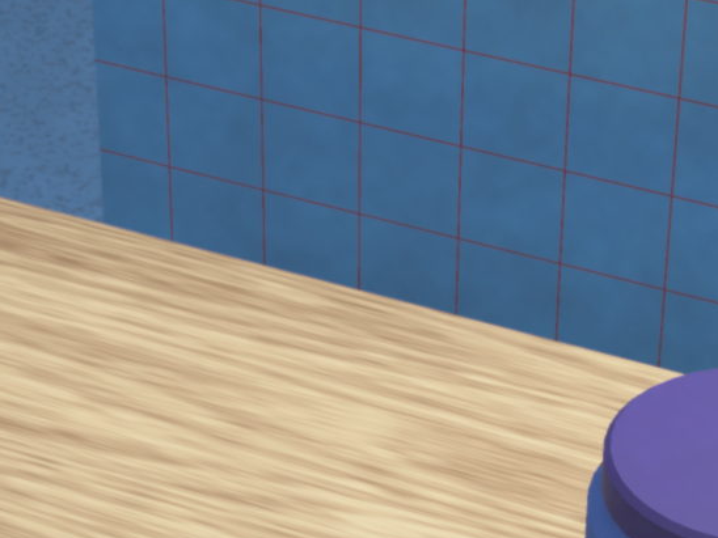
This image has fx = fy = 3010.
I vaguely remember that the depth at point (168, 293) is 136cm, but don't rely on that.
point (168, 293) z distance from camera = 112cm
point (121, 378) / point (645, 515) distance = 32cm
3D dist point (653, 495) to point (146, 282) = 36cm
